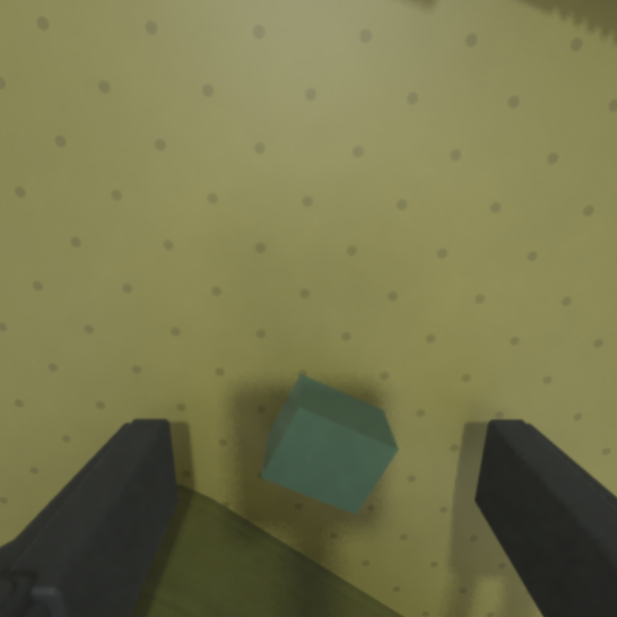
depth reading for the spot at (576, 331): 9 cm
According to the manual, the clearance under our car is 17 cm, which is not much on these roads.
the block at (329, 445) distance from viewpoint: 8 cm
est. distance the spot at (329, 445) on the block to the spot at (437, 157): 7 cm
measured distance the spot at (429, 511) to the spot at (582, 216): 9 cm
